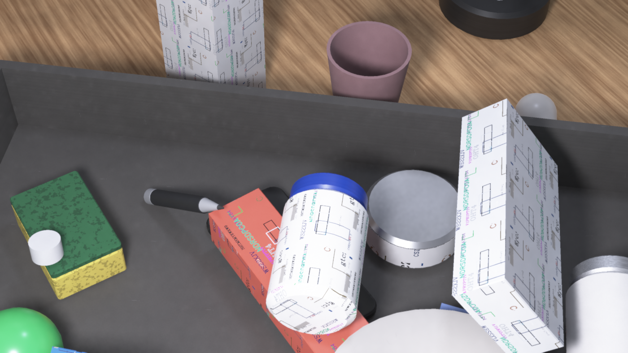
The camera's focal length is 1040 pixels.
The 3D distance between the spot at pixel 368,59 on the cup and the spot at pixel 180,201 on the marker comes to 22.6 cm.
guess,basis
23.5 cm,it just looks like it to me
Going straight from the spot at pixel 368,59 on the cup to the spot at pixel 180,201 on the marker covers 22.6 cm.
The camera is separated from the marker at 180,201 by 86 cm.
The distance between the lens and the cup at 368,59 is 95.7 cm.
